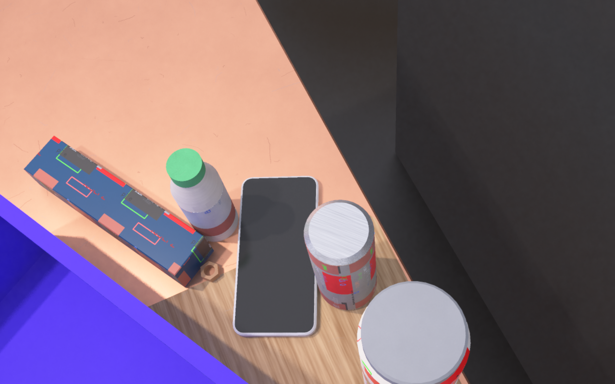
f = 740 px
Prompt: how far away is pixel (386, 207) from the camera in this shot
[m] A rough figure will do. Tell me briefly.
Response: The camera sees pixel (386, 207) at a depth of 1.67 meters.

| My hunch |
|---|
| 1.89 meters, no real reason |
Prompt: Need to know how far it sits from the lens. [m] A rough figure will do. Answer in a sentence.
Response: Seen from the camera, pixel (386, 207) lies at a depth of 1.67 meters.

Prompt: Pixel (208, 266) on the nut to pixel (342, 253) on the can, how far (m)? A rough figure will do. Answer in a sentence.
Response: In the real scene, pixel (208, 266) on the nut and pixel (342, 253) on the can are separated by 0.19 meters, point to point.

